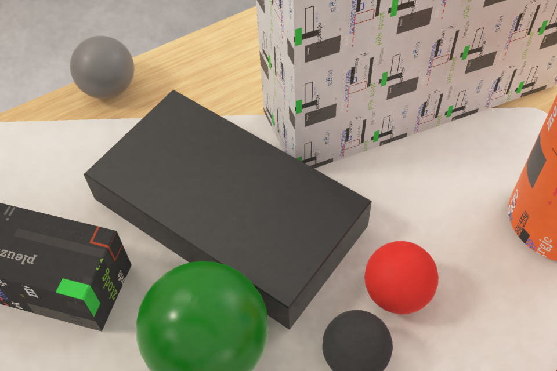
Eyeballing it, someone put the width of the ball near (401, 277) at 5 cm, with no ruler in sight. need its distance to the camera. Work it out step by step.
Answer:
Real size ≈ 3.9 cm
Edges: (364, 277), (438, 277)
Size in pixels = 438 − 364 = 74 px
Focal length ≈ 690 px
Depth = focal length × real size / size in pixels = 690 × 3.9 / 74 = 36.4 cm
